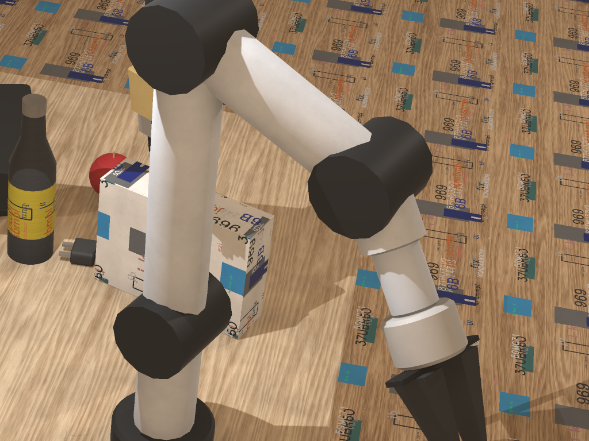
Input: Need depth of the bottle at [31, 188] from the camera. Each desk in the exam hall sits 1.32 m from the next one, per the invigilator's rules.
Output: 1.91 m
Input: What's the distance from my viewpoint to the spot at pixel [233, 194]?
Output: 2.17 m
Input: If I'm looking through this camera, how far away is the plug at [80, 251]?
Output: 1.98 m
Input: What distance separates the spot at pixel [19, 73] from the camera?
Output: 3.58 m
